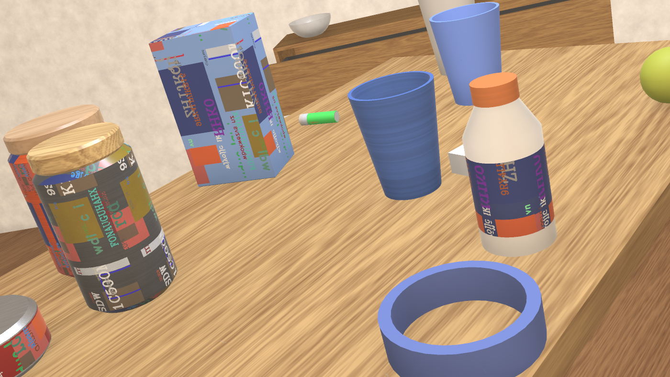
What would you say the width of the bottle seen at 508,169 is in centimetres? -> 5 centimetres.
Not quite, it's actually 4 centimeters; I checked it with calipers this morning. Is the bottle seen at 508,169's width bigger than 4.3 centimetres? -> No.
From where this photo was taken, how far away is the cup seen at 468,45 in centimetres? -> 59.7 centimetres.
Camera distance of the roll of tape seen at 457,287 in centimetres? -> 34.7 centimetres.
